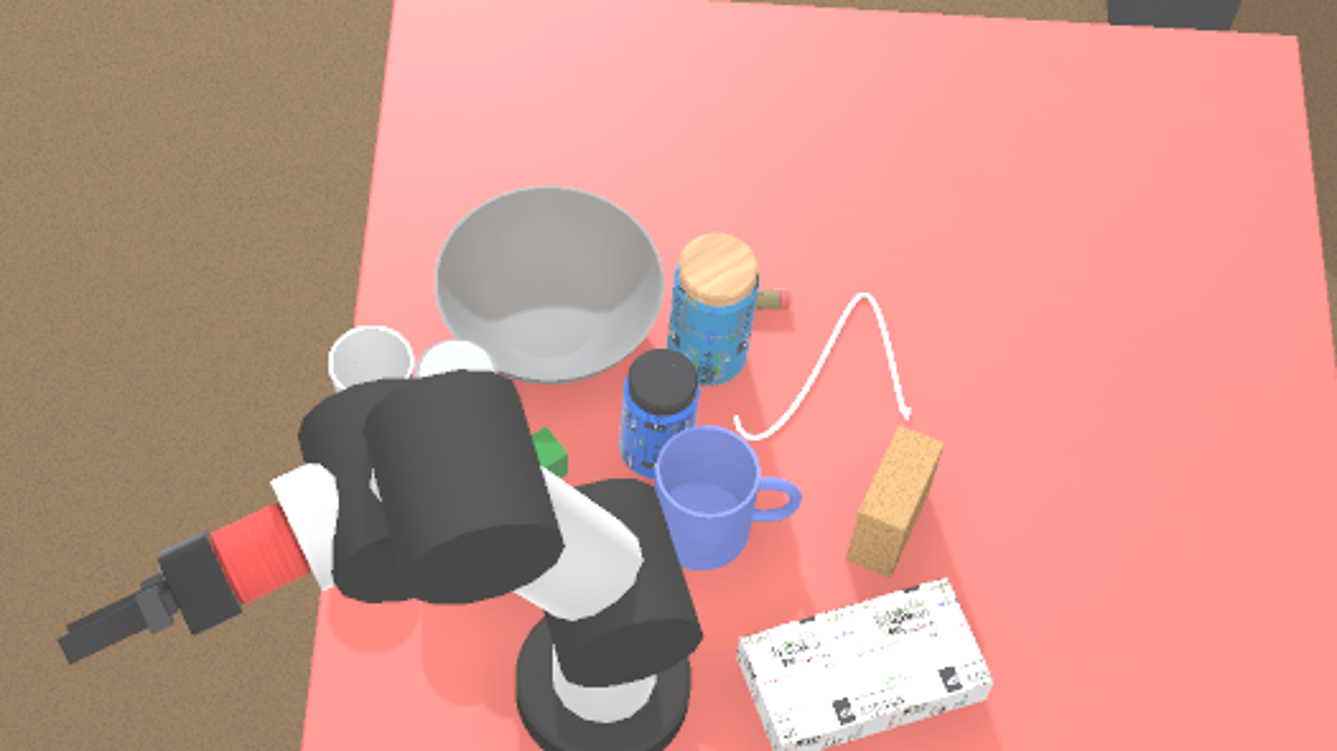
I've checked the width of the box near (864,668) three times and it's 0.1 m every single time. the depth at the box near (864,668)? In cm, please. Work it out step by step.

Real size = 10.0 cm (given)
Edge pixels: (846, 608), (883, 730)
Size in the image = sqrt((883 - 846)**2 + (730 - 608)**2) = 127 px
Focal length ~ 2410 px
Distance from the camera = focal length * real size / size in the image = 2410 * 10.0 / 127 = 189.8 cm
